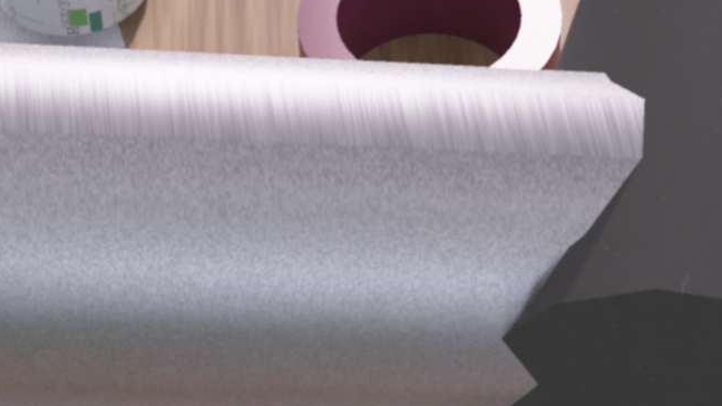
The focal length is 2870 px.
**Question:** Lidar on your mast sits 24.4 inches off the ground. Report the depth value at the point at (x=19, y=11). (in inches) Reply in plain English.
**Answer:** Around 48.3 inches.

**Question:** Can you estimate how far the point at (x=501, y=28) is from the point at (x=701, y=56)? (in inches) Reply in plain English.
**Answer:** My estimate is 26.2 inches.

